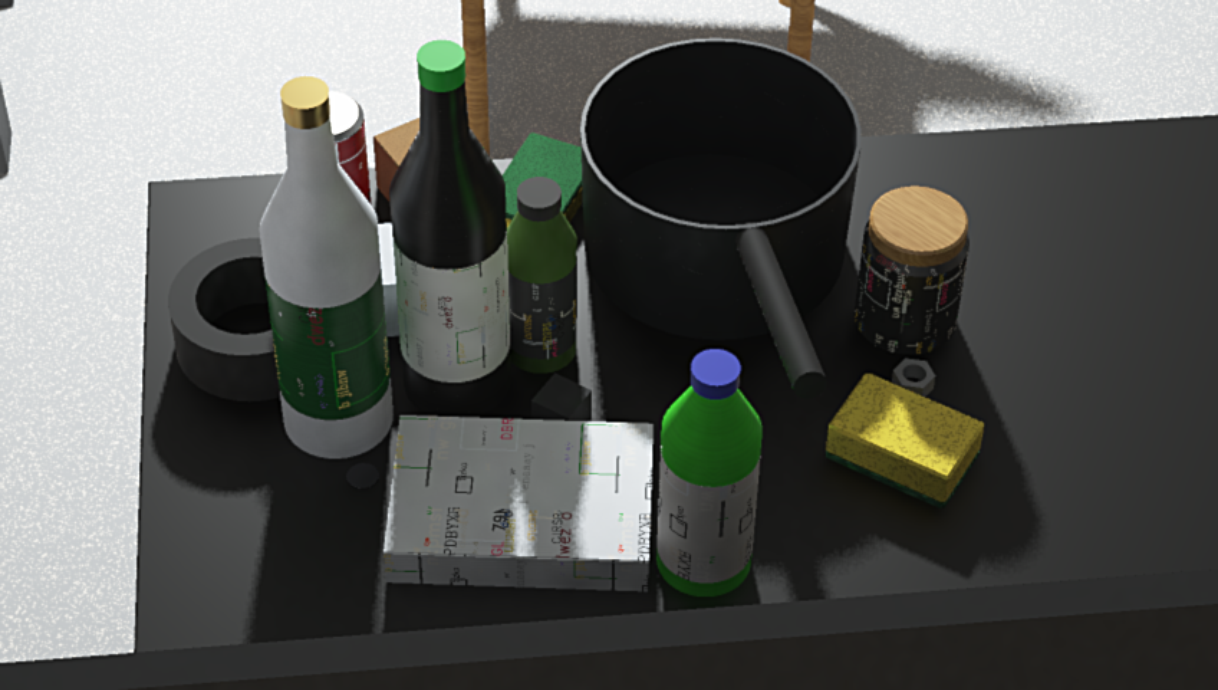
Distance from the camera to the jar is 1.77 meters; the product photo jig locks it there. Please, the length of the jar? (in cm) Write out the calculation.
Depth ≈ 177.0 cm (given)
Opposite edges: (902, 352), (923, 187)
Size in pixels = sqrt((923 - 902)^2 + (352 - 187)^2) = 166 px
Focal length ≈ 2510 px
Actual size = depth * size in pixels / focal length = 177.0 * 166 / 2510 = 11.7 cm
